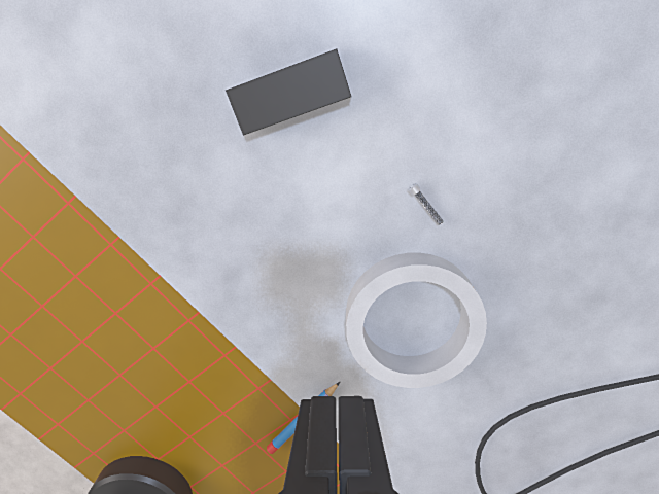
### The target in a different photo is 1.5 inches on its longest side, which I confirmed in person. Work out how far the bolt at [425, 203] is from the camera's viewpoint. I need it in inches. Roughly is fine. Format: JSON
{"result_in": 12}

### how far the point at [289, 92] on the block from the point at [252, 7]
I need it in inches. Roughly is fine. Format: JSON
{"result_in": 2}

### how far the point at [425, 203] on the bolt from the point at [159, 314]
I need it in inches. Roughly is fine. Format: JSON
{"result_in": 9}

